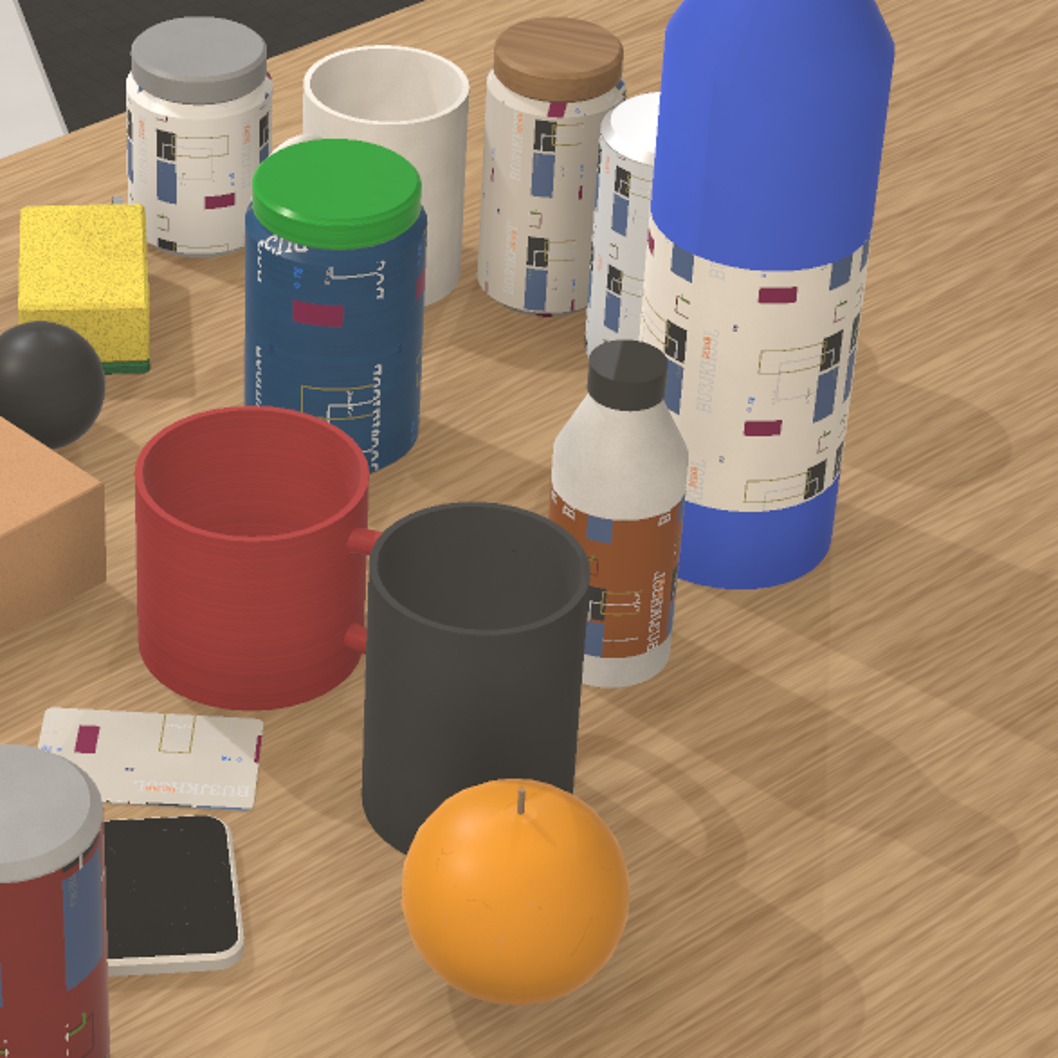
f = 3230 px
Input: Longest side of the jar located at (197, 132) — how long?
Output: 0.11 metres
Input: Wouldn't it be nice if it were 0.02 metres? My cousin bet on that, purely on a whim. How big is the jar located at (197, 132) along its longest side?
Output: 0.11 metres
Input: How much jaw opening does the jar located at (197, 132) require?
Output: 0.07 metres
